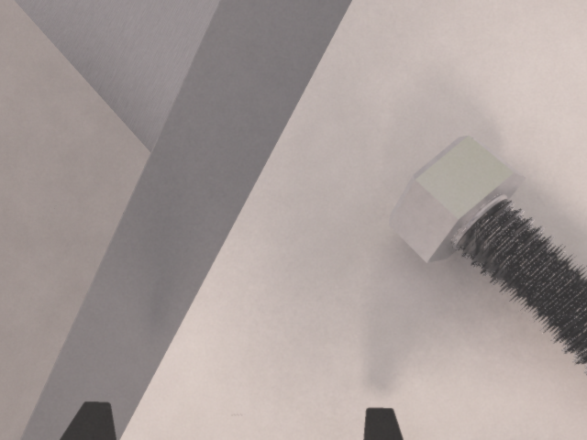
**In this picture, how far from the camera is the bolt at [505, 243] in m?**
0.124

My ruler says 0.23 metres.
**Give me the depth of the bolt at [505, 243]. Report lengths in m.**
0.23

